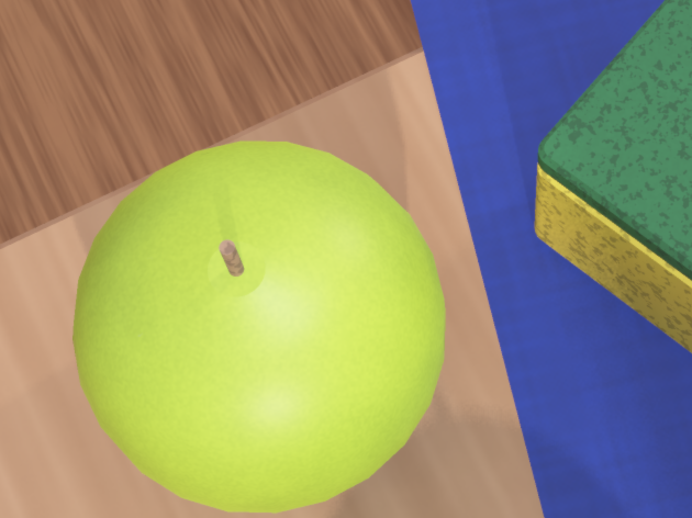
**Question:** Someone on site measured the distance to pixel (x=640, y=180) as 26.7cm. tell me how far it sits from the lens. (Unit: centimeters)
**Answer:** 26.7 centimeters

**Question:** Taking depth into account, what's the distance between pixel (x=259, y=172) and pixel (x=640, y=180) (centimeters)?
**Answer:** 5.9 centimeters

